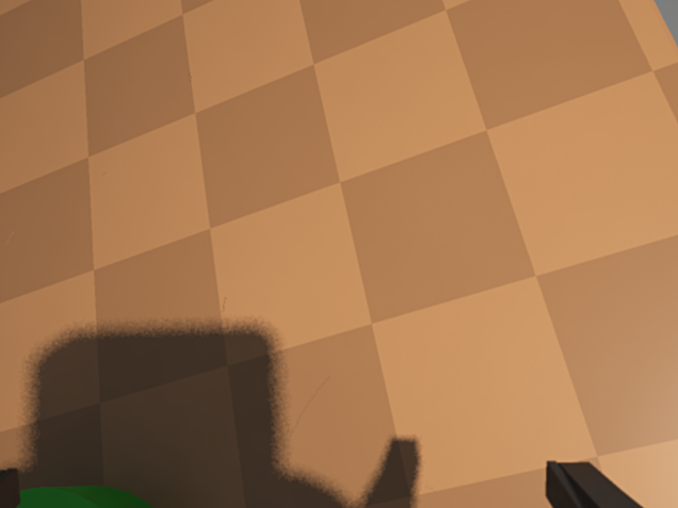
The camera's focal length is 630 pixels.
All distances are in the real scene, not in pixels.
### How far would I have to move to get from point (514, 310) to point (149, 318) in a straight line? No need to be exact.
~13 centimeters.

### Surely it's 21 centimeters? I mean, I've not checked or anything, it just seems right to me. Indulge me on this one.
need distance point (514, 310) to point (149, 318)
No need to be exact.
~13 centimeters.

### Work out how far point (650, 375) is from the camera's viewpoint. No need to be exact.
~17 centimeters.

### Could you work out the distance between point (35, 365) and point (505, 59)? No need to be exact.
~21 centimeters.

